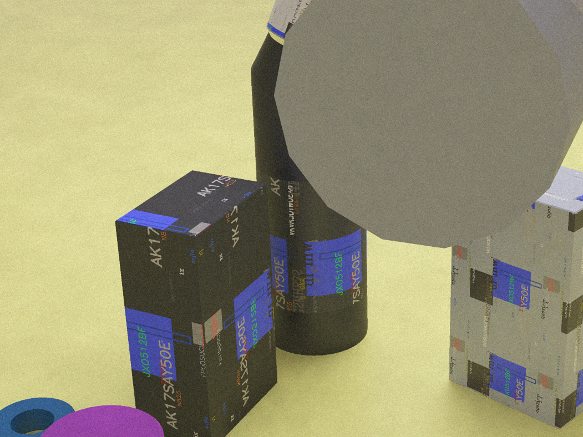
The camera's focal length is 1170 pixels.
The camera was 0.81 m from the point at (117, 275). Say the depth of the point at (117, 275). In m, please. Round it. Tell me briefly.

0.81 m.

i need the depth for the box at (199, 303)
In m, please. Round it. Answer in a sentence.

That's 0.58 m.

